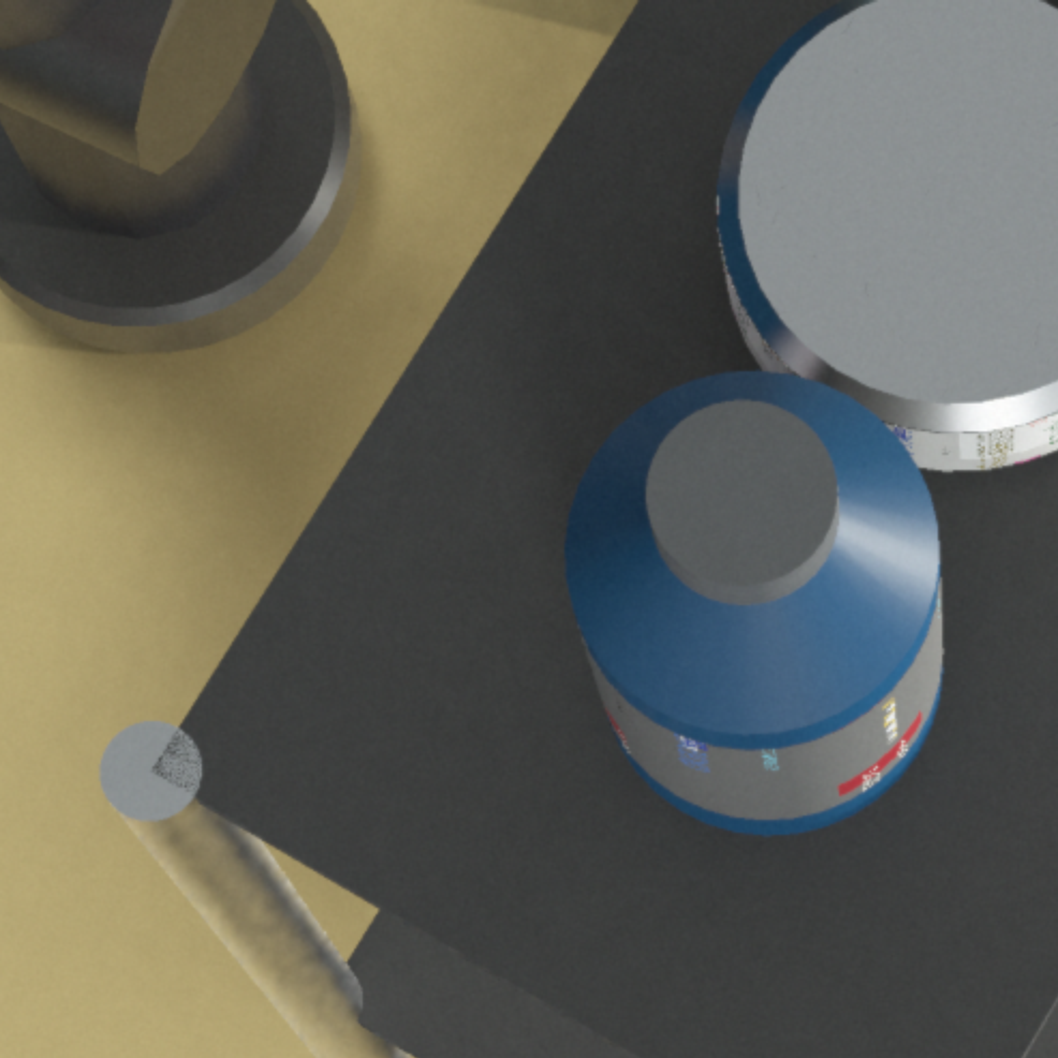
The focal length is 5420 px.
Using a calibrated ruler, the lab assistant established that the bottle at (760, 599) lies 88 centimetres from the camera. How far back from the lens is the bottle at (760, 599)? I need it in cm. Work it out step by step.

Distance from the camera = 88.0 cm (from the question)
Answer: 88.0 cm
